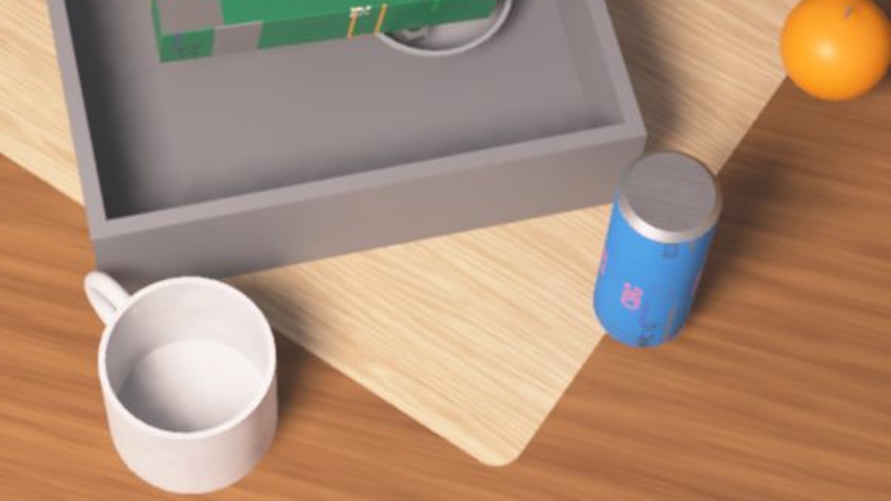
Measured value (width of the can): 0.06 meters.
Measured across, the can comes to 0.06 meters.
